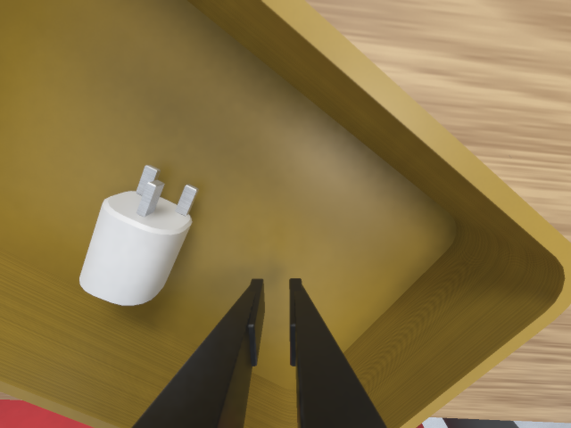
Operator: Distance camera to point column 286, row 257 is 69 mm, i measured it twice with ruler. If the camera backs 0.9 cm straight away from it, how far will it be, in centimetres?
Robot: 7.8
